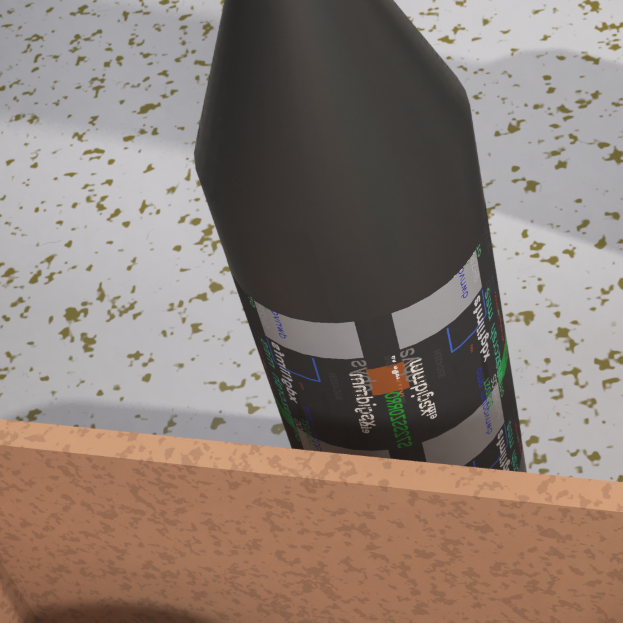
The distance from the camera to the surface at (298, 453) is 40.8cm.
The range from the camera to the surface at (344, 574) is 43.6cm.
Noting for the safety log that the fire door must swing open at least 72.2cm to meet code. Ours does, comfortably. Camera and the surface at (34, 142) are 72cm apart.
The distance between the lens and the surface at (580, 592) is 40.7cm.
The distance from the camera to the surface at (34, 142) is 72cm.
